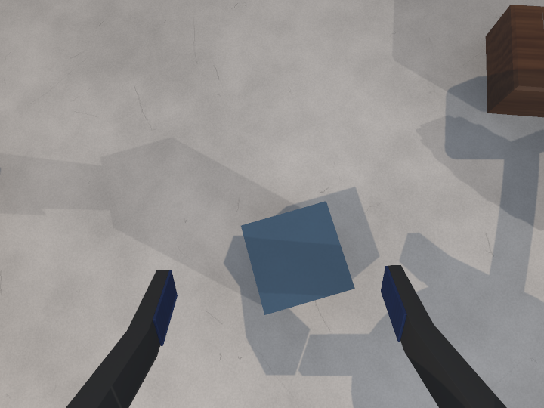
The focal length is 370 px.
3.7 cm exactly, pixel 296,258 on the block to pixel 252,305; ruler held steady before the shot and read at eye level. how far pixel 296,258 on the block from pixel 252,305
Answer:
3.7 cm
